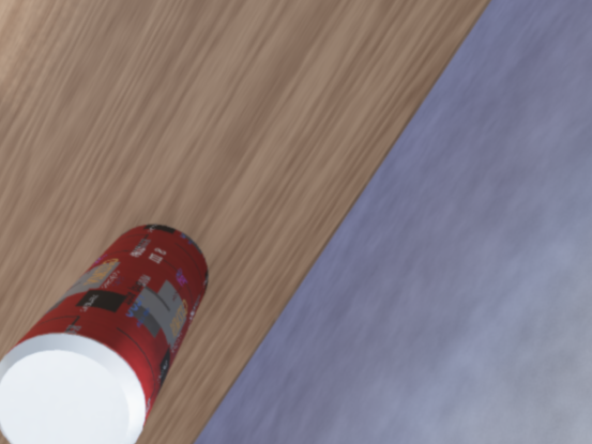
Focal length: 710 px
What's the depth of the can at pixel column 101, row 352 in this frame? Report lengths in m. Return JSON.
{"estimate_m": 0.238}

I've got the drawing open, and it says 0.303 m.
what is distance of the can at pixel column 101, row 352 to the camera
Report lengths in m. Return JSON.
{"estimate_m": 0.303}

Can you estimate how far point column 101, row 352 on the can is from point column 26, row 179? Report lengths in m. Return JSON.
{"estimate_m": 0.198}

